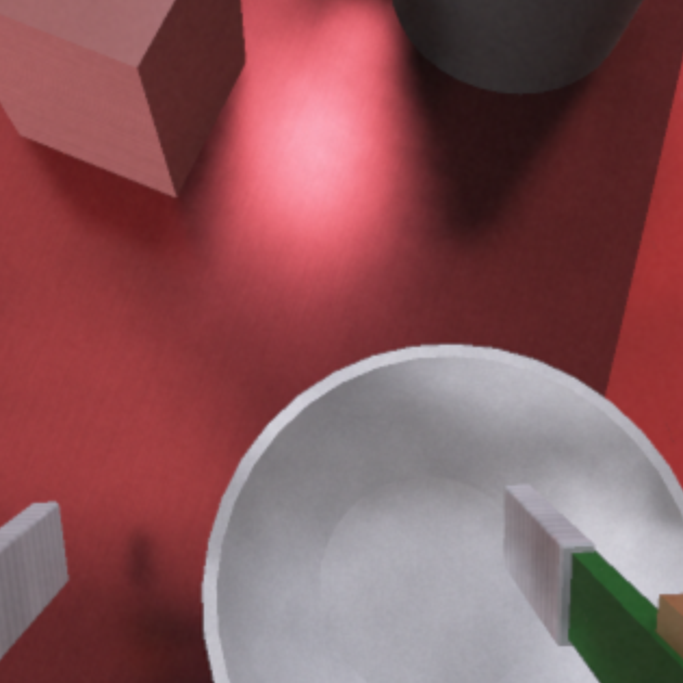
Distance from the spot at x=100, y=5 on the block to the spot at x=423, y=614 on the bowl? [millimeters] 176
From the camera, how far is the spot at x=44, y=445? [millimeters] 186
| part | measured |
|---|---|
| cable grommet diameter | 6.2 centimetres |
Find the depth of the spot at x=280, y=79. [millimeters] 234
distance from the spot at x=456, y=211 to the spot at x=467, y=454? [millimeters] 82
